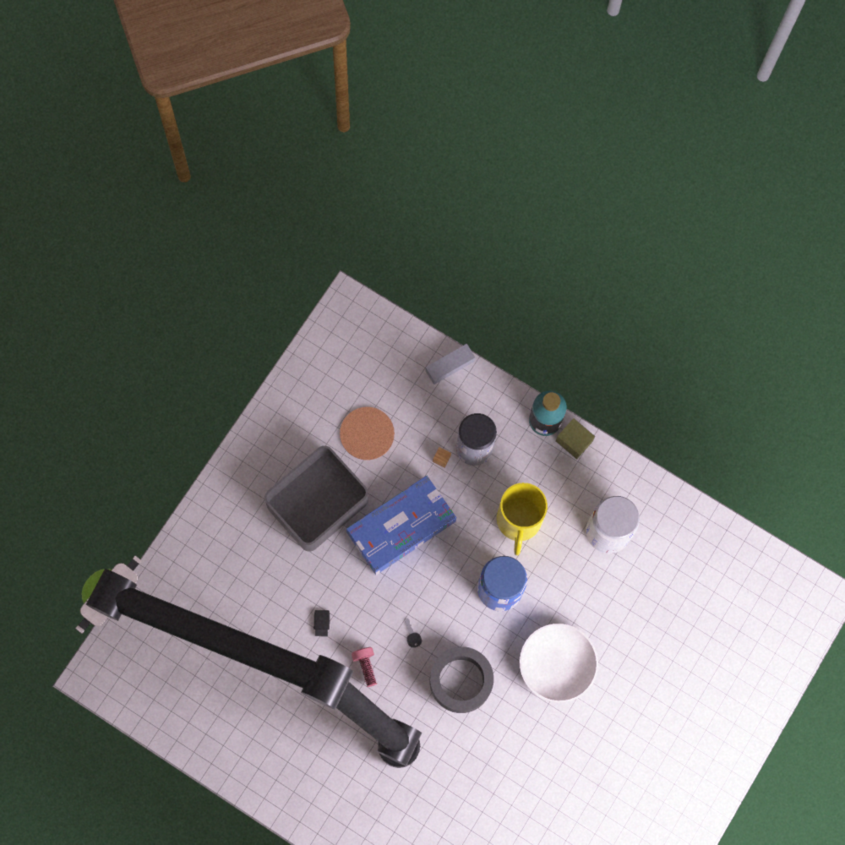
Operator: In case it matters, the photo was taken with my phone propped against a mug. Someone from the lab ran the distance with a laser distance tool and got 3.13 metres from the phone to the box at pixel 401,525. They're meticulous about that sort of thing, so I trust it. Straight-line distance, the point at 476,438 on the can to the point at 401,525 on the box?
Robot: 0.21 metres.
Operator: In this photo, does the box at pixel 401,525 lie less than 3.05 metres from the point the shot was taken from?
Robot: No.
